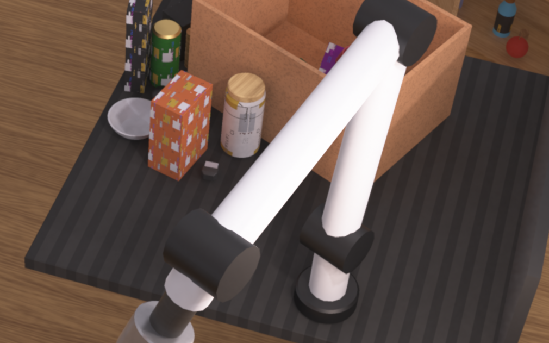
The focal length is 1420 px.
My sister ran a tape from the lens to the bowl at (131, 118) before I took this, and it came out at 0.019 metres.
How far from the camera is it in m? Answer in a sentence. It looks closer to 2.6 metres, so I'd double-check that 0.019 metres.
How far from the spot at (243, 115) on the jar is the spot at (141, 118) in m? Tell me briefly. Straight line: 0.23 metres.
